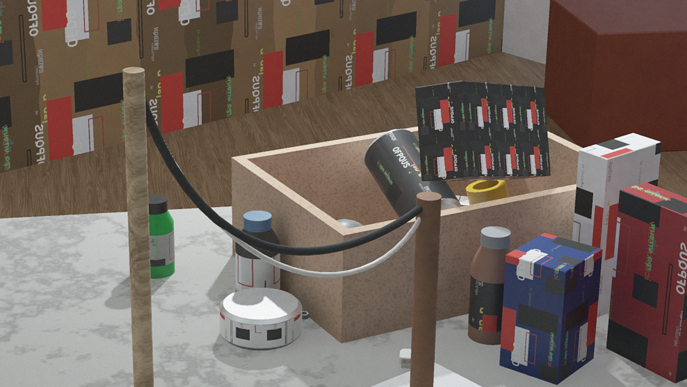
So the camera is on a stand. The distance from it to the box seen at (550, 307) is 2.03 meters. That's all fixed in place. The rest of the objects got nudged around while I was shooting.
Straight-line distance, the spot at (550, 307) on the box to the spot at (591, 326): 0.1 meters.
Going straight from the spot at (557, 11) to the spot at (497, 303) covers 4.17 meters.
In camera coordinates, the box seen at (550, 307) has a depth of 2.03 meters.
